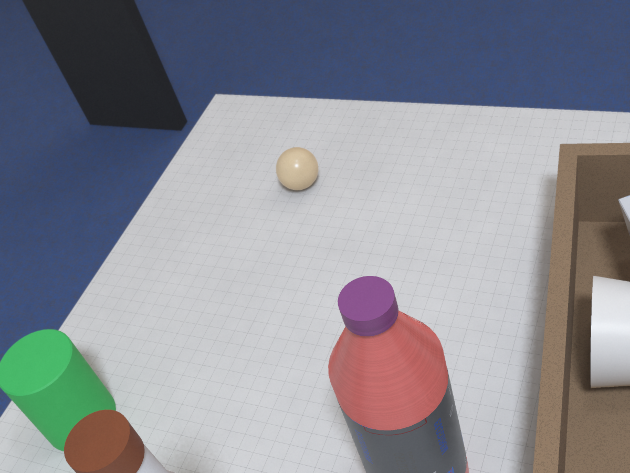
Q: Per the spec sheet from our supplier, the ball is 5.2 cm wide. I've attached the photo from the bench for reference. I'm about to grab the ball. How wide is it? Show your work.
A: True size = 5.2 cm (as stated)
No estimate is needed, so the answer is 5.2 cm.
